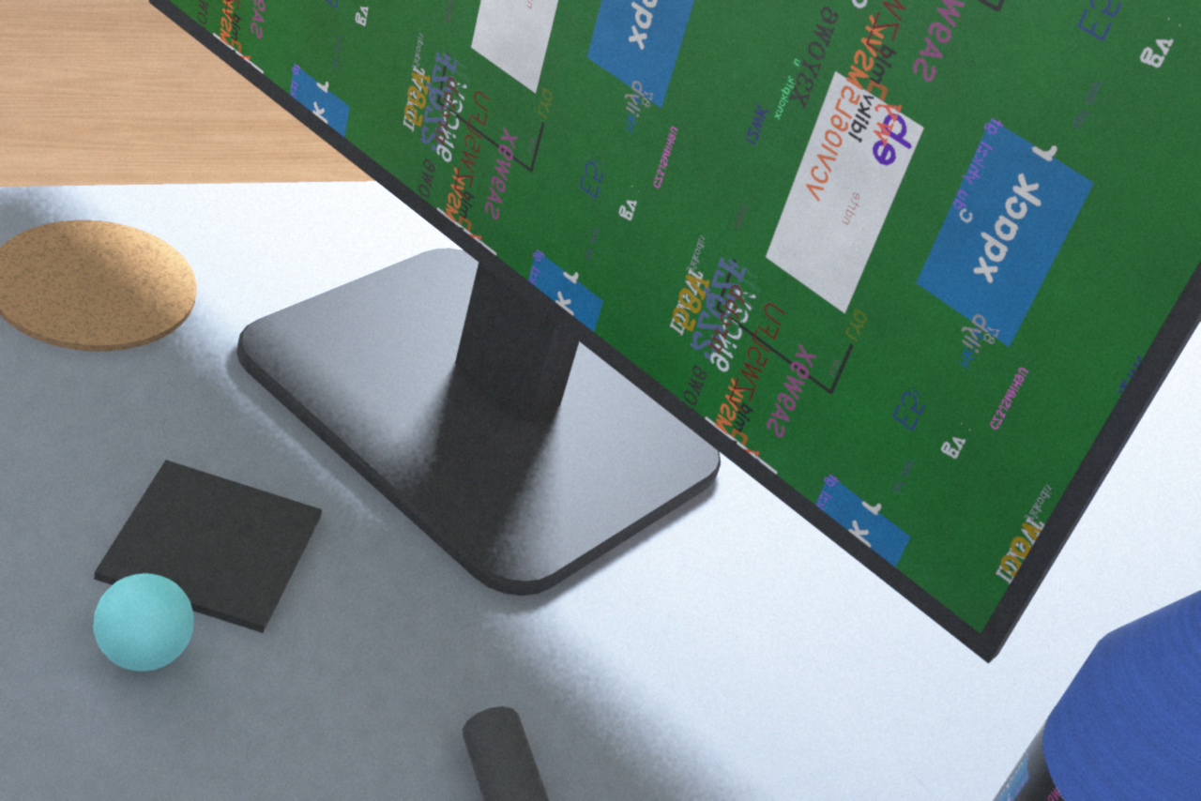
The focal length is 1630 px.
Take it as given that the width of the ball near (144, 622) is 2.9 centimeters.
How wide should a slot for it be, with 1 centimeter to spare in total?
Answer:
It works out to 3.9 centimeters.
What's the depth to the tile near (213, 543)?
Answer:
55.2 centimeters.
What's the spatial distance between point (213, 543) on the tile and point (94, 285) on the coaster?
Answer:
Straight line: 14.3 centimeters.
